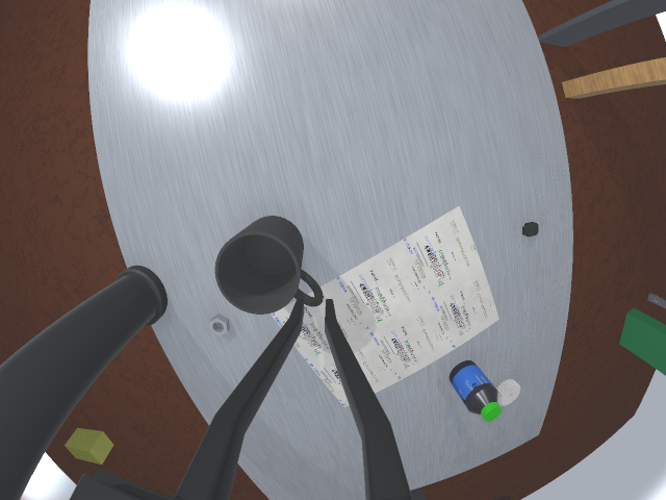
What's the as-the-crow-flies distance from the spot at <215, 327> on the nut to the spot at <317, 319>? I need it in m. Close to 0.146 metres.
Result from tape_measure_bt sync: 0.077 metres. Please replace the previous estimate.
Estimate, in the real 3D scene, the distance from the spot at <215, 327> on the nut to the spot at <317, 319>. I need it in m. I get 0.077 metres.
